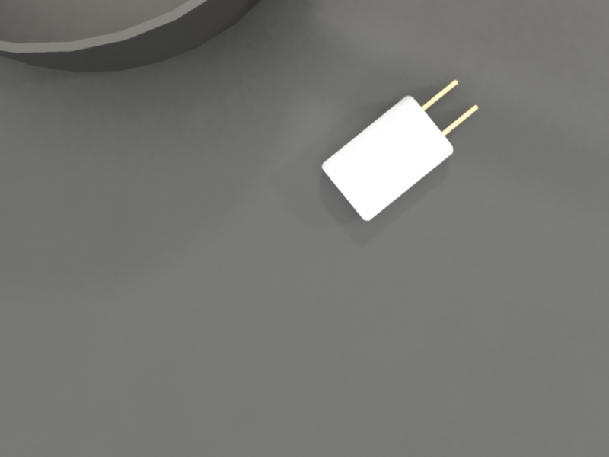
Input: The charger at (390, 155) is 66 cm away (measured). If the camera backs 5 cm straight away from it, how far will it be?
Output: 71 cm.
